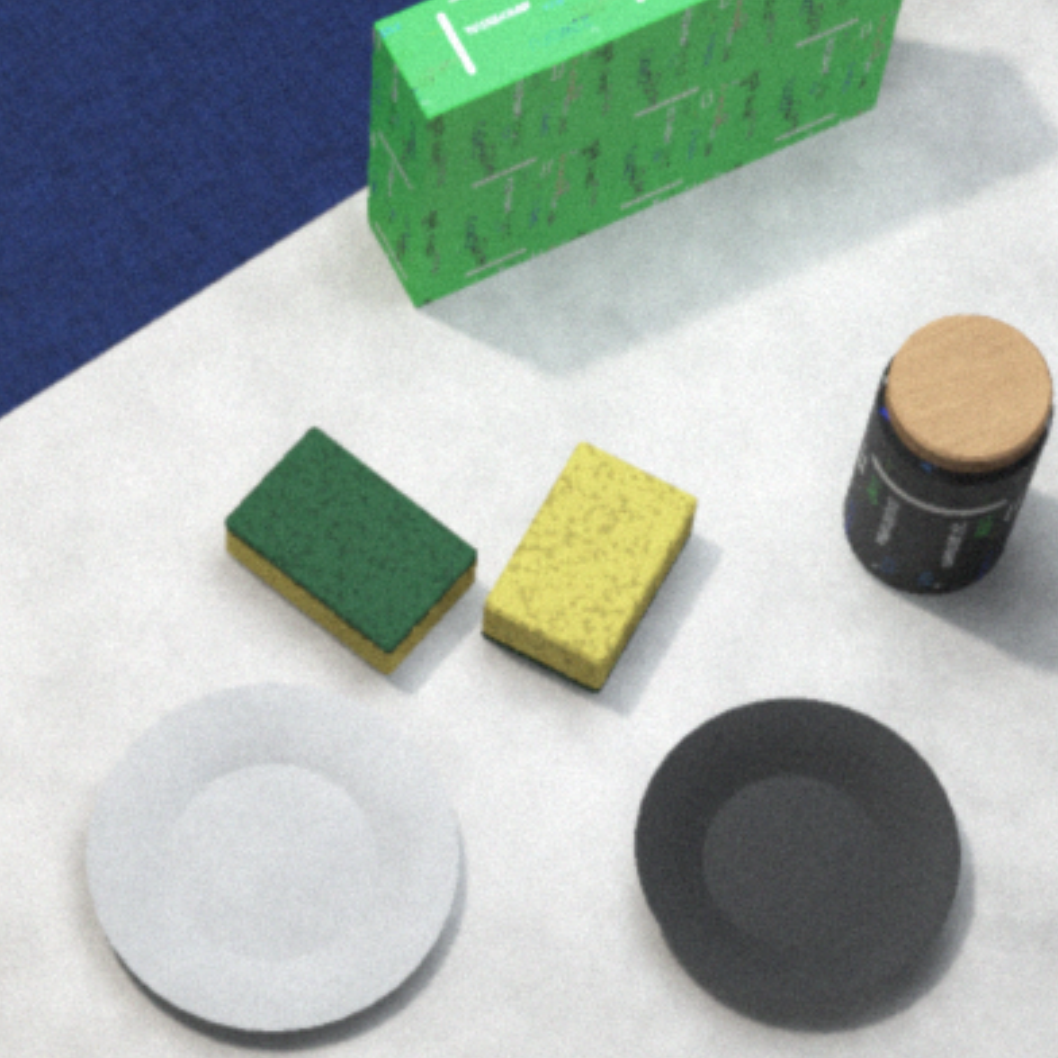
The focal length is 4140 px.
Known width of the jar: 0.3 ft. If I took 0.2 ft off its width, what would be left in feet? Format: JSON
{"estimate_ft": 0.1}
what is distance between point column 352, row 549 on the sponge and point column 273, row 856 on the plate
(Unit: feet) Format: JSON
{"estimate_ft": 0.6}
